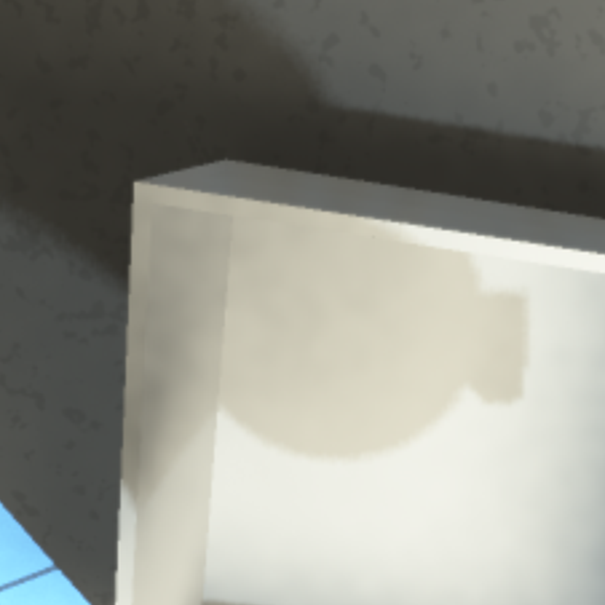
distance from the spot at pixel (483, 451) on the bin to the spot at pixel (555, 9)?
I get 5 inches.

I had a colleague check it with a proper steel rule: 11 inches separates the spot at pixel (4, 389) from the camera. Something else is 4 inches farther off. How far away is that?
It works out to 15 inches.

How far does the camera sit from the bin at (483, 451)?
10 inches from the camera.

